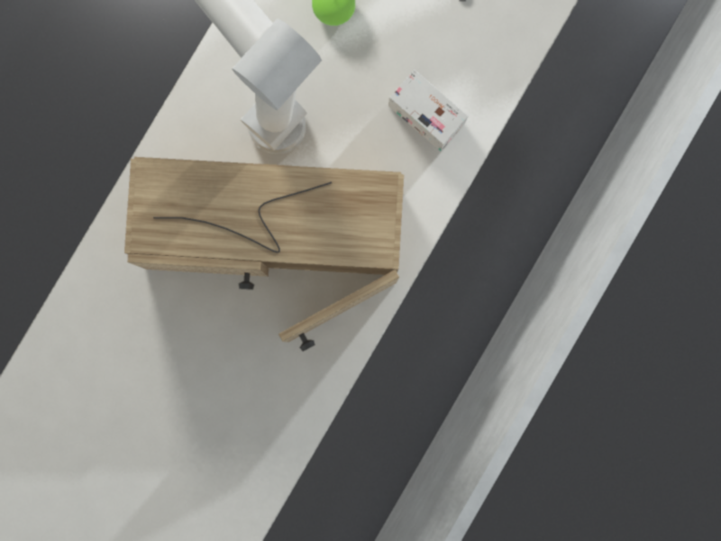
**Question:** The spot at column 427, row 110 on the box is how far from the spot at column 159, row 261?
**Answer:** about 0.52 meters

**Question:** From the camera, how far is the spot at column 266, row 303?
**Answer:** about 2.31 meters

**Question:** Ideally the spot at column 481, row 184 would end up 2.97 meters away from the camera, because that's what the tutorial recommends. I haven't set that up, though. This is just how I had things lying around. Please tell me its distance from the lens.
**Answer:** about 3.06 meters

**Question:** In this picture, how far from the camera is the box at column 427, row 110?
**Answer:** about 2.25 meters

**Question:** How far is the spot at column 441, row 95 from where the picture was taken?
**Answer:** about 2.25 meters

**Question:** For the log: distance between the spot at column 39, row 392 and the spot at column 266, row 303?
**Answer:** about 0.42 meters

